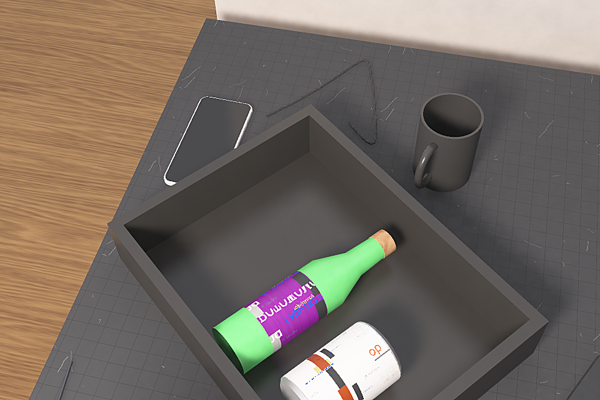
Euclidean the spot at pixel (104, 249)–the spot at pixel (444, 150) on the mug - 44 centimetres
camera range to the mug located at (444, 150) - 95 centimetres
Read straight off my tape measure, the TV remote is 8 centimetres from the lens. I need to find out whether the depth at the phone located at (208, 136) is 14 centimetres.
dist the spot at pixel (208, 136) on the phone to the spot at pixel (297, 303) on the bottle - 32 centimetres
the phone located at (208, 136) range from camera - 107 centimetres
